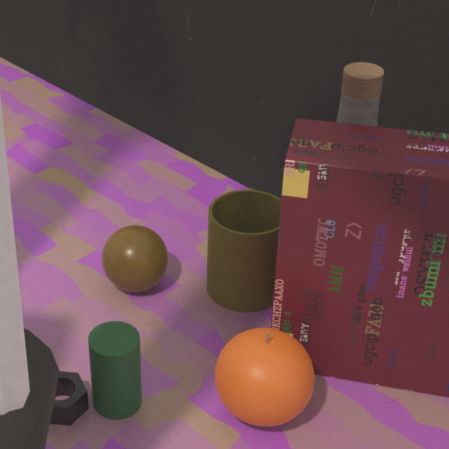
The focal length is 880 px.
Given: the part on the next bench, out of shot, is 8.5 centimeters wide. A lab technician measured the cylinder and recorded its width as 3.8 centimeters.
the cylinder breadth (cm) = 3.8
